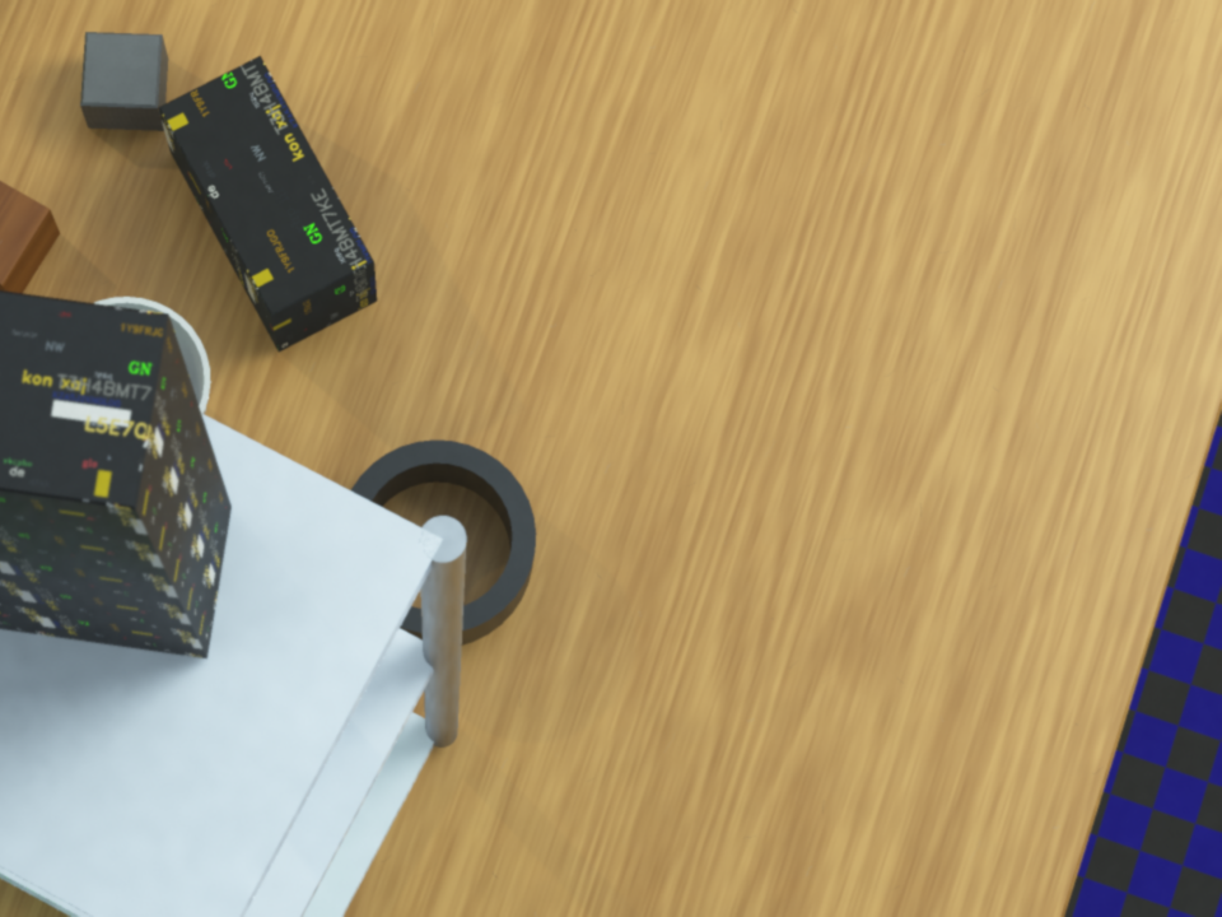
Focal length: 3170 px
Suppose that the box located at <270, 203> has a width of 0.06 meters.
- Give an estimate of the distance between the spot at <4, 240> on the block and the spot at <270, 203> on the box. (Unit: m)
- around 0.13 meters
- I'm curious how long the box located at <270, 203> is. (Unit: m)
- around 0.13 meters
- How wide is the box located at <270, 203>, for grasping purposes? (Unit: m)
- 0.06 meters
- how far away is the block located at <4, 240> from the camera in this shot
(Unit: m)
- around 1.54 meters
